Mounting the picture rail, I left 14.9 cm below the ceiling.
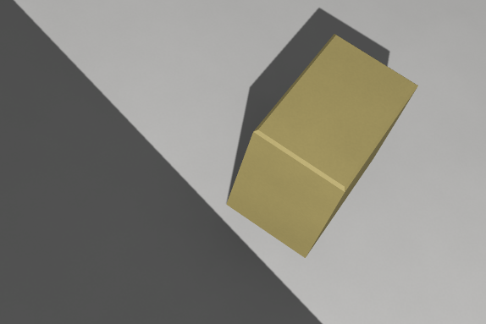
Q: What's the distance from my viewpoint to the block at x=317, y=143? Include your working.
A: Actual size ~ 3.7 cm
Edge pixels: (271, 110), (363, 173)
Apparent size = sqrt((363 - 271)**2 + (173 - 110)**2) = 112 px
Focal length ~ 850 px
Distance = focal length * actual size / apparent size = 850 * 3.7 / 112 = 28.1 cm
